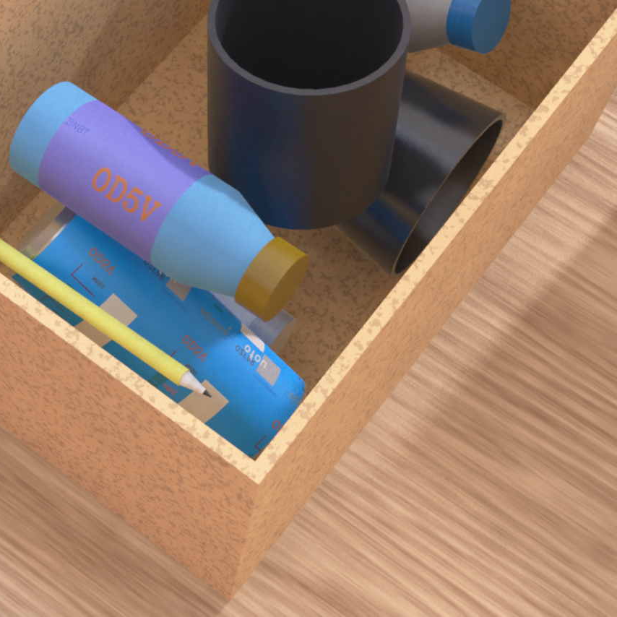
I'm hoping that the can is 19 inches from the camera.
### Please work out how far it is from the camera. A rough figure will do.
About 24 inches.

